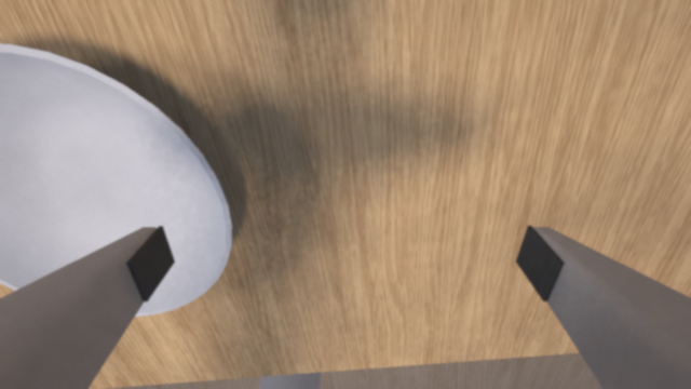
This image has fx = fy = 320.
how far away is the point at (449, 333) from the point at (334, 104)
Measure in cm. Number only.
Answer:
21.6
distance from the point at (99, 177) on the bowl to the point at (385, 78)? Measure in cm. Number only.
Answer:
17.2
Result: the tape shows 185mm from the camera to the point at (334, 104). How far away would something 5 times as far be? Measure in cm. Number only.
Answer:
92.5
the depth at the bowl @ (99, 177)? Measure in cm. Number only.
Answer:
20.1
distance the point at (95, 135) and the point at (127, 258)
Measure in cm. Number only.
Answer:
15.4
